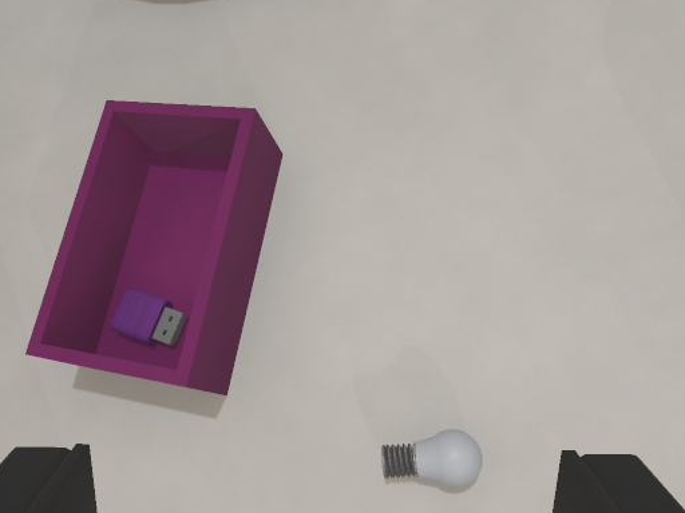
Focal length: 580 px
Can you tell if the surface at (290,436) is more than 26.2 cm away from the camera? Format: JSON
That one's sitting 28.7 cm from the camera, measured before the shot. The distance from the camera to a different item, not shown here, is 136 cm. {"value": true}
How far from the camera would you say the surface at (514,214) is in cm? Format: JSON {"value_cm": 30.1}
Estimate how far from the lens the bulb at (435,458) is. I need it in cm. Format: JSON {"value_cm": 25.1}
